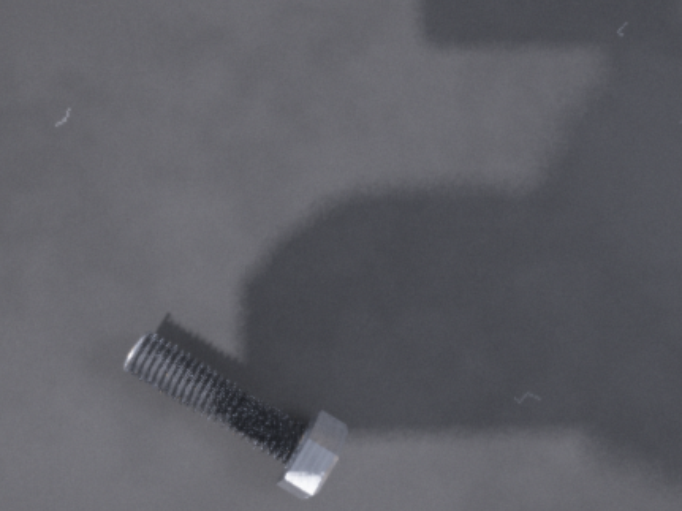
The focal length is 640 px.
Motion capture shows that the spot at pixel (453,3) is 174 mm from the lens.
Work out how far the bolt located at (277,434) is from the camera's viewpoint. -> About 157 mm.
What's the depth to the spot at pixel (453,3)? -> 174 mm.
